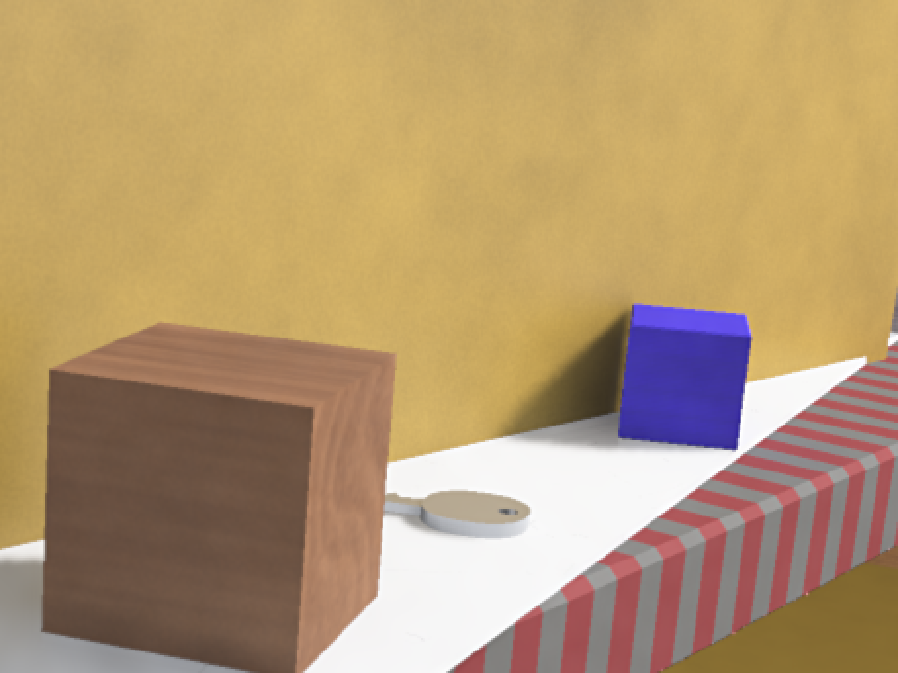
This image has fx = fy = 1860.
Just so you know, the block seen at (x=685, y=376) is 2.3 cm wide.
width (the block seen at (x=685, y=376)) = 2.3 cm
